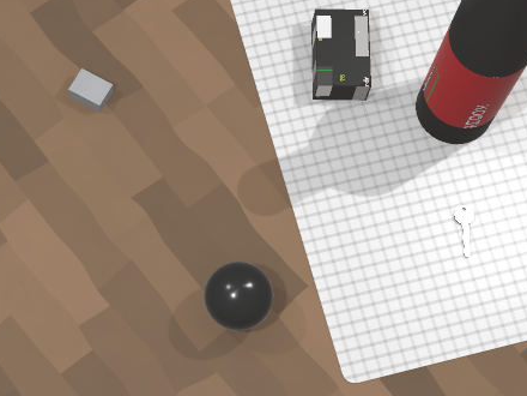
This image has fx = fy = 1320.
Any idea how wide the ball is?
0.061 meters

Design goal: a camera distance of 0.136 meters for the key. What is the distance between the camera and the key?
1.256 meters

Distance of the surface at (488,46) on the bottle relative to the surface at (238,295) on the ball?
0.301 meters

